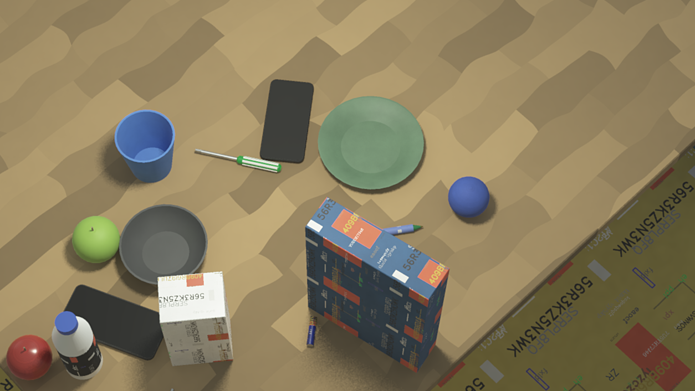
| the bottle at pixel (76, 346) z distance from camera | 6 ft |
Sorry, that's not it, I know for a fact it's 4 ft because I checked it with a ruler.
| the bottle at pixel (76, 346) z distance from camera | 4 ft |
